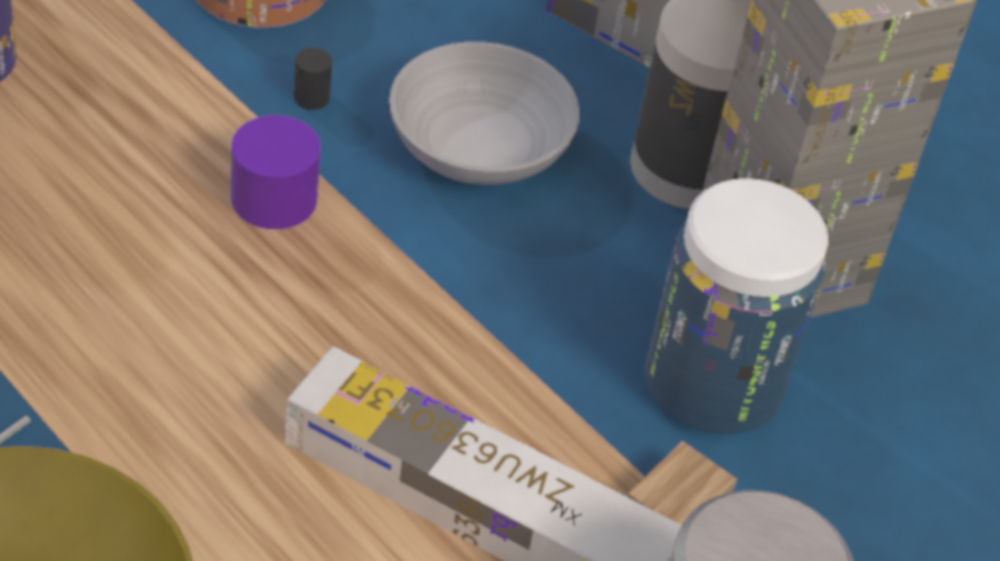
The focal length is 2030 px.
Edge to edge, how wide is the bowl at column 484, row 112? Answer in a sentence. For the bowl at column 484, row 112, the width is 102 millimeters.
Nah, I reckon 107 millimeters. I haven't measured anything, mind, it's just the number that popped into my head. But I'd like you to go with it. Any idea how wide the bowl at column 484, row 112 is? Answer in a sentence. The physical width of the bowl at column 484, row 112 comes out to 102 millimeters.
